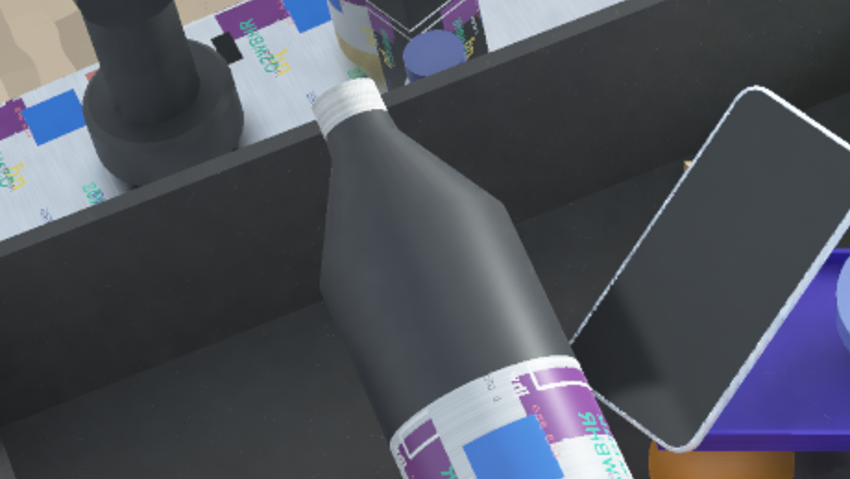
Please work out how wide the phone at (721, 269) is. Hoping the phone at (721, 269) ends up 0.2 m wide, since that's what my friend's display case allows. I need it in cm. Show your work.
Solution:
Distance from the camera ≈ 139.1 cm
Endpoints: (651, 224), (785, 316)
Span in the image = sqrt((785 - 651)^2 + (316 - 224)^2) = 163 px
Focal length ≈ 3160 px
True span = distance from the camera * span in the image / focal length = 139.1 * 163 / 3160 = 7.2 cm
